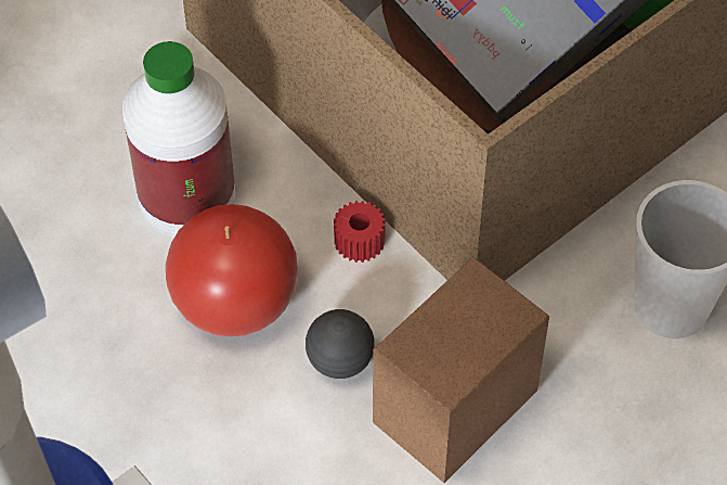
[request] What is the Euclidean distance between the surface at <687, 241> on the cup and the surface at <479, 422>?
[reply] about 184 millimeters
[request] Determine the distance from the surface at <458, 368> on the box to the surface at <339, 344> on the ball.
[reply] about 97 millimeters
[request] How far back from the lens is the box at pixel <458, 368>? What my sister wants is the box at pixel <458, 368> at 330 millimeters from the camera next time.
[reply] about 1039 millimeters
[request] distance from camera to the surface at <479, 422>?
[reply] about 1080 millimeters
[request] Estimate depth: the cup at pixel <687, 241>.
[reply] about 1148 millimeters
